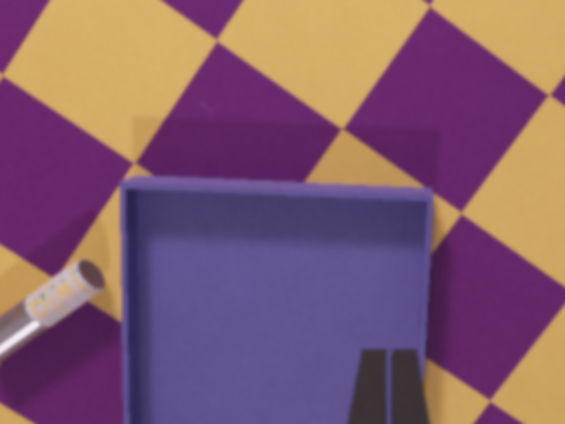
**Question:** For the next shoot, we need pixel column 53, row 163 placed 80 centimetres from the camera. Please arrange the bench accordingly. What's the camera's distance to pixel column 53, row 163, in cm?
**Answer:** Approximately 27.8 centimetres.

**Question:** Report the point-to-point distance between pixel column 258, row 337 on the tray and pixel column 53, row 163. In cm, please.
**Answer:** I'd say 10.2 centimetres.

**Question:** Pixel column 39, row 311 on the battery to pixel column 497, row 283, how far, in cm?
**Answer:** They're about 17.2 centimetres apart.

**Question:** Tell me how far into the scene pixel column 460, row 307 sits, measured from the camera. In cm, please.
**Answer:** Close to 26.7 centimetres.

